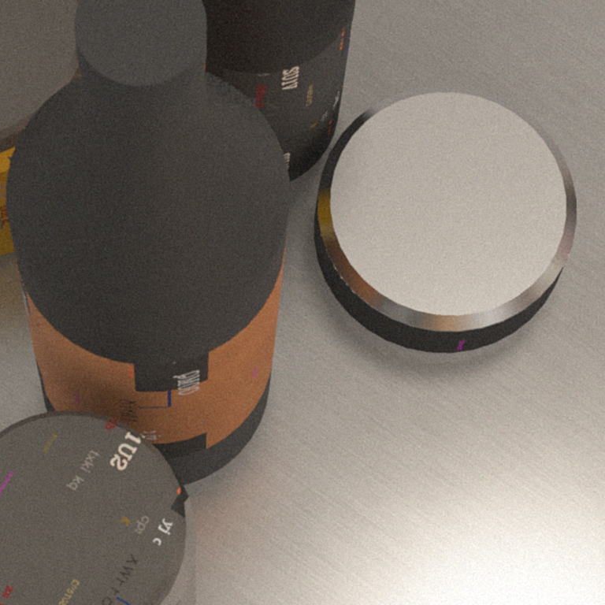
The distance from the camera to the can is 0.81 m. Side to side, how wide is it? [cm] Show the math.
Distance = 81.0 cm (as stated)
Edge pixels: (321, 173), (564, 264)
Span in pixels = √((564 − 321)² + (264 − 173)²) = 259 px
Focal length ≈ 2710 px
Physical span = distance × span in pixels / focal length = 81.0 × 259 / 2710 = 7.7 cm
